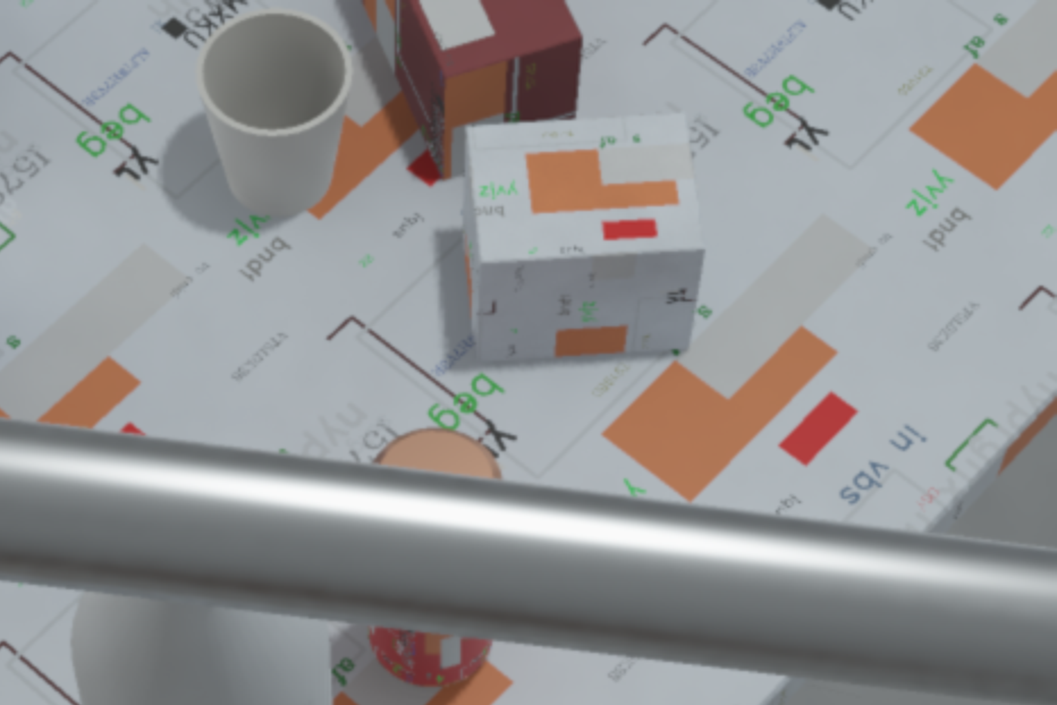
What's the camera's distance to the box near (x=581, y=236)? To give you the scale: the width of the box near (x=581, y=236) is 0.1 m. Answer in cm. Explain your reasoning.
Physical size ≈ 10.0 cm (your figure)
Edges: (463, 244), (701, 229)
Size in pixels = √((701 − 463)² + (244 − 229)²) = 238 px
Focal length ≈ 3080 px
Distance from the camera = focal length × physical size ÷ size in pixels = 3080 × 10.0 ÷ 238 = 129.4 cm
